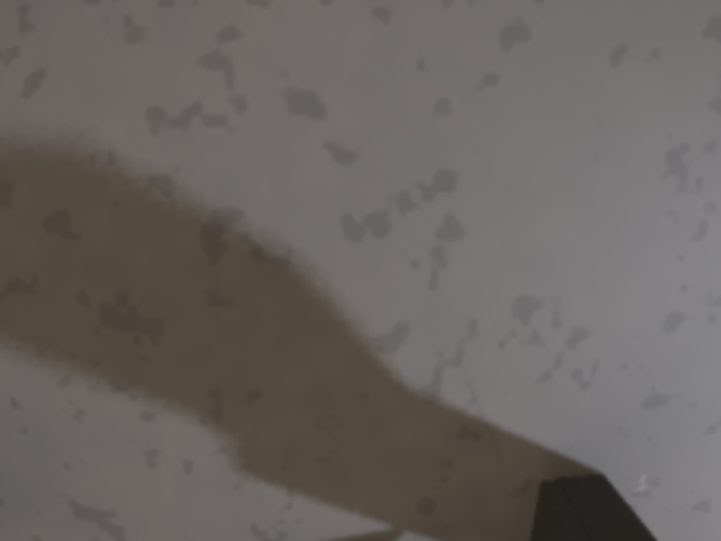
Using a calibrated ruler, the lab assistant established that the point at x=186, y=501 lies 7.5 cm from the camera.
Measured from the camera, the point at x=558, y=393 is 7.1 cm away.
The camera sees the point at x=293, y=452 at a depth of 7.3 cm.
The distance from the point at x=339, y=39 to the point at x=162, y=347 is 3.6 cm.
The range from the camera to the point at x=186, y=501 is 7.5 cm.
